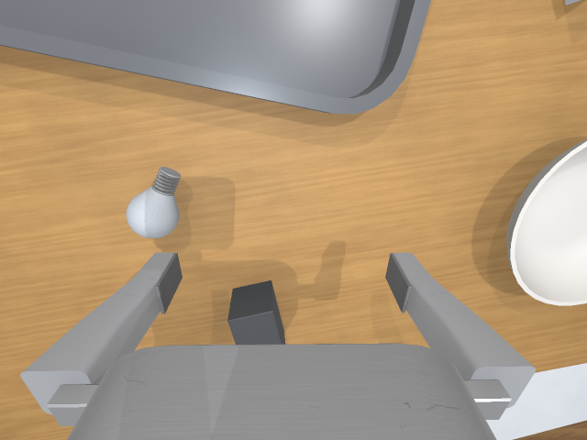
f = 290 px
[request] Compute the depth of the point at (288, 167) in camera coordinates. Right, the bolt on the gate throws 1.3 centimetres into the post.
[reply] 18.1 centimetres
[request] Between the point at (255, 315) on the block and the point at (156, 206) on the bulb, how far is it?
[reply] 8.4 centimetres
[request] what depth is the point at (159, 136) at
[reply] 16.7 centimetres
